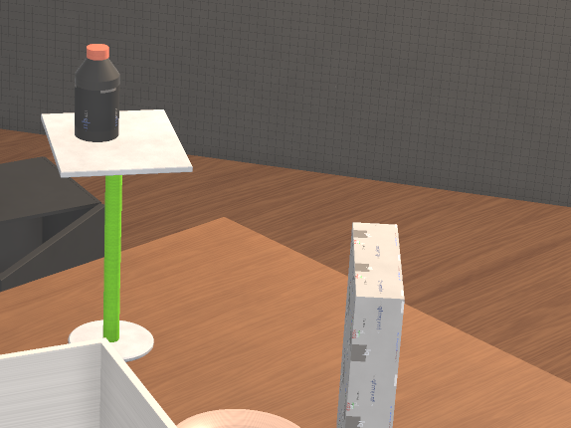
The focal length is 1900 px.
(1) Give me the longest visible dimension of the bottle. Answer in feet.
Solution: Around 0.4 feet, longest side.
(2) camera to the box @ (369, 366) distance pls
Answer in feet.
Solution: 7.4 feet, roughly.
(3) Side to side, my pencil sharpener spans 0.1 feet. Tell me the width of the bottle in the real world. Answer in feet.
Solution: It's about 0.2 feet across.
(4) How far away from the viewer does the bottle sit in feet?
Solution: It's roughly 8.3 feet from the lens.
